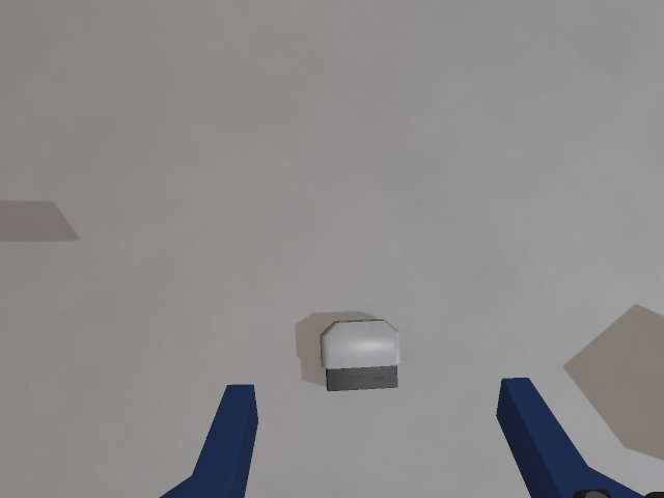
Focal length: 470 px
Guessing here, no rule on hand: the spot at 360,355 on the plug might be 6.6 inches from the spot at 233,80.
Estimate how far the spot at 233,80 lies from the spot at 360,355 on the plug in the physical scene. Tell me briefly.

About 6 inches apart.

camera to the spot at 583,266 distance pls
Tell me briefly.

Depth: 9.8 inches.

